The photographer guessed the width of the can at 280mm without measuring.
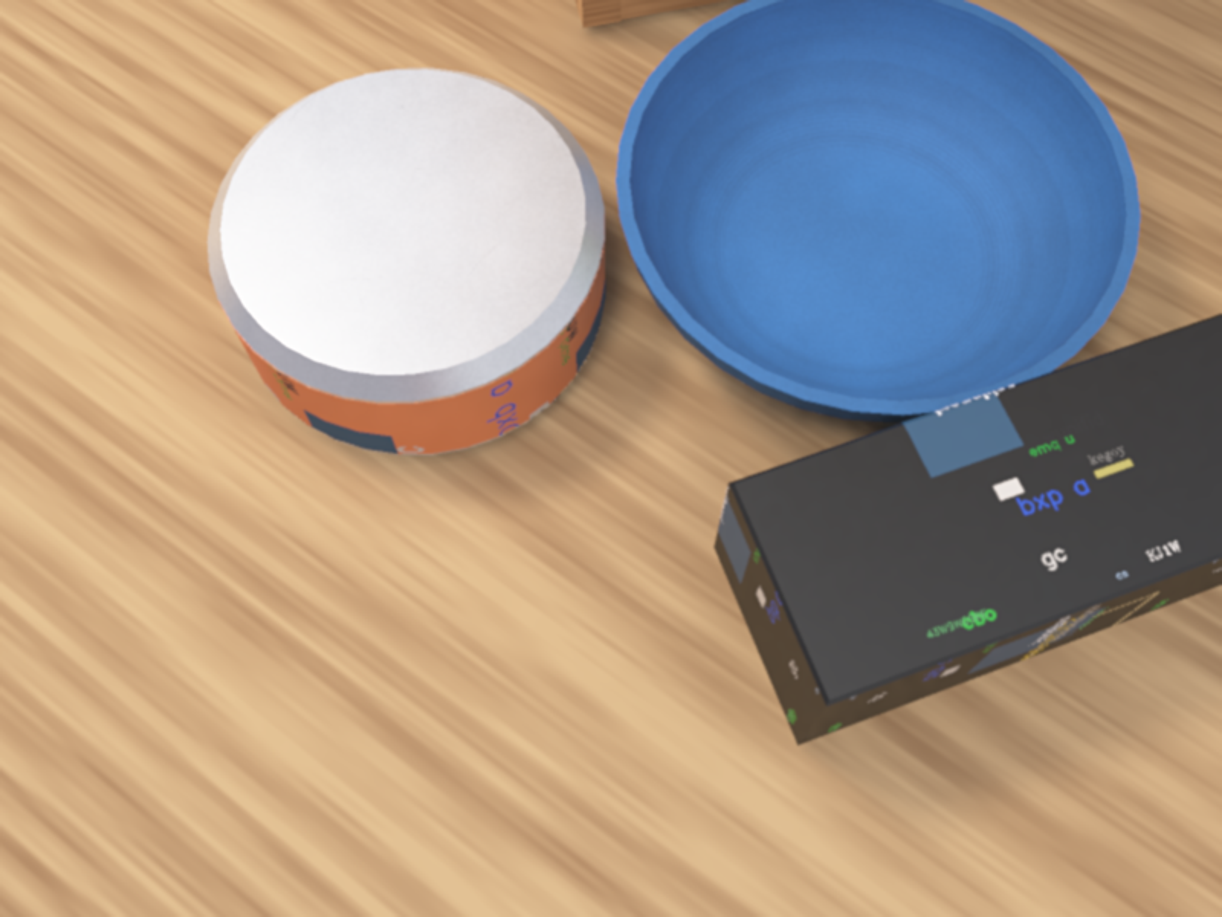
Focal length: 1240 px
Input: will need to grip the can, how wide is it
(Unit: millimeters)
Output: 82mm
